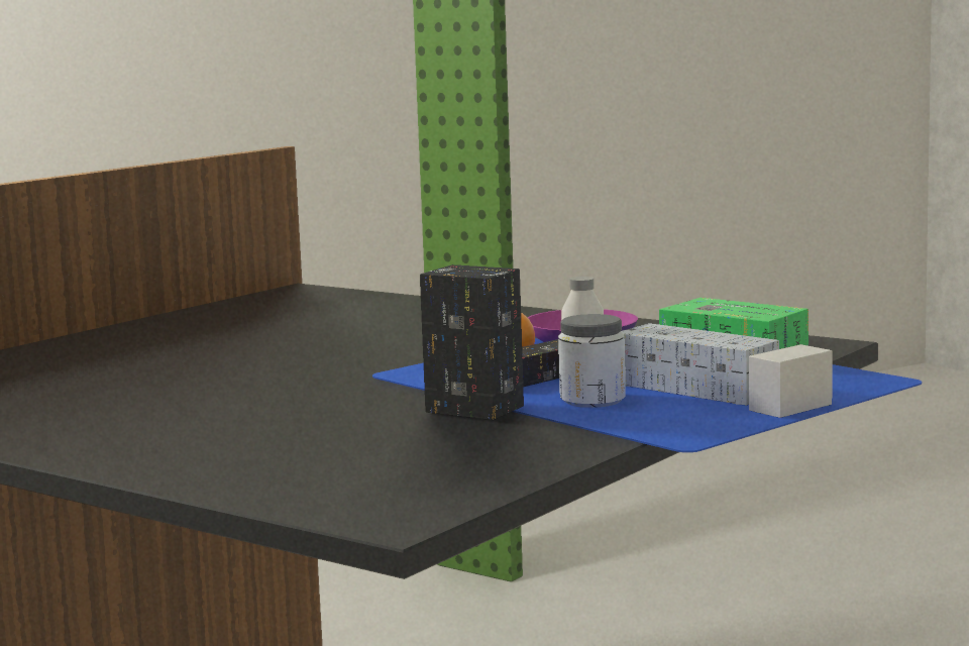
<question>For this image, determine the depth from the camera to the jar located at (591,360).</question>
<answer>about 1.94 meters</answer>
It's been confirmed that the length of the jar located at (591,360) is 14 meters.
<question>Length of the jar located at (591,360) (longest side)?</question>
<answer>Roughly 0.11 meters. The 14 meters figure must have the wrong number or unit.</answer>
